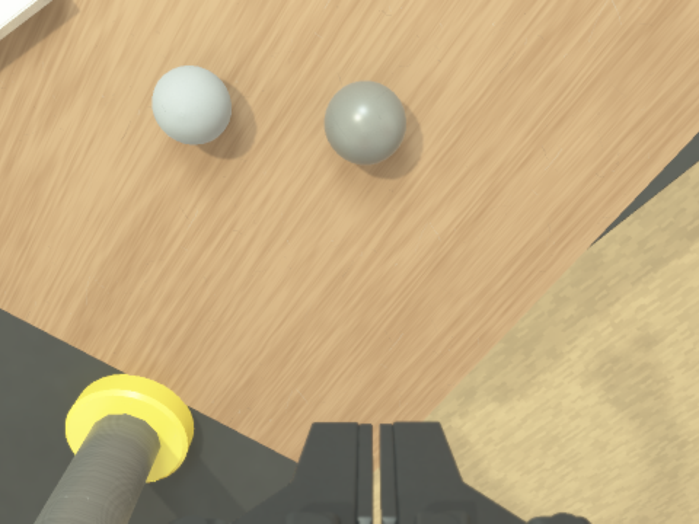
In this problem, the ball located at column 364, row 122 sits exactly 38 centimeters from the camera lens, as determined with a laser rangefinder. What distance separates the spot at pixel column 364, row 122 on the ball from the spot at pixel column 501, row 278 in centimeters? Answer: Approximately 18 centimeters
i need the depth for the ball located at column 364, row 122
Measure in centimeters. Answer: 38 centimeters
